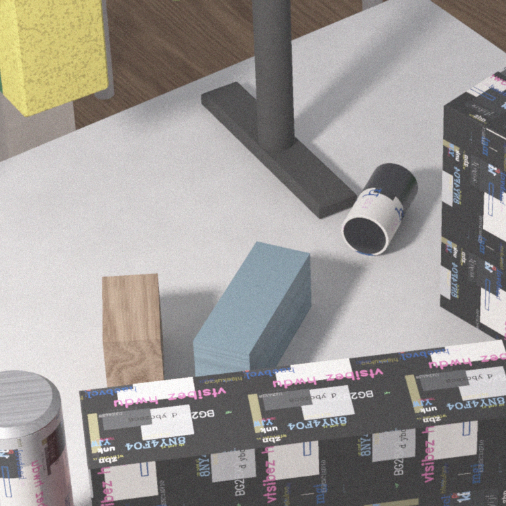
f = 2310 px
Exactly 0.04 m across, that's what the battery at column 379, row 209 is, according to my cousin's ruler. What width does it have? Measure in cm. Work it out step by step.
Real size = 4.0 cm (given)
No estimate is needed, so the answer is 4.0 cm.
